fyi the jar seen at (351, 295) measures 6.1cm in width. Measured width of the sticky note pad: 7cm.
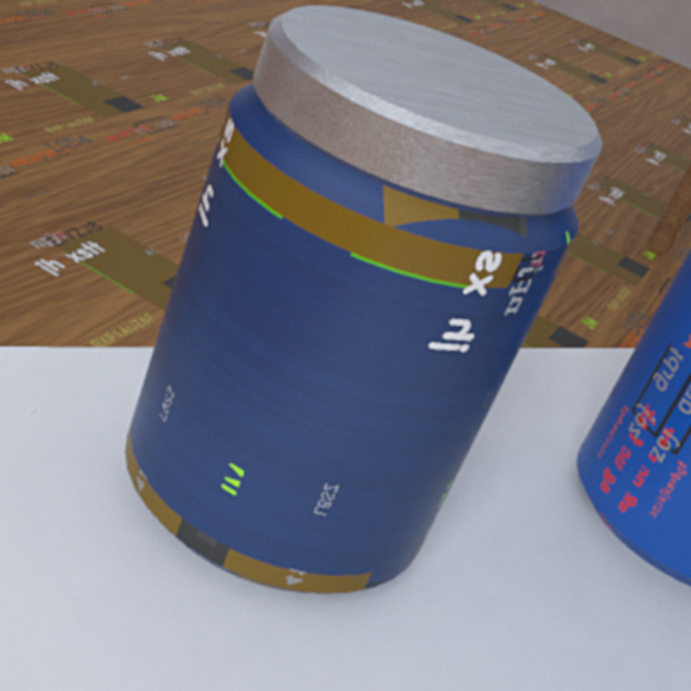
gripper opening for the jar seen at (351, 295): 6.1cm.
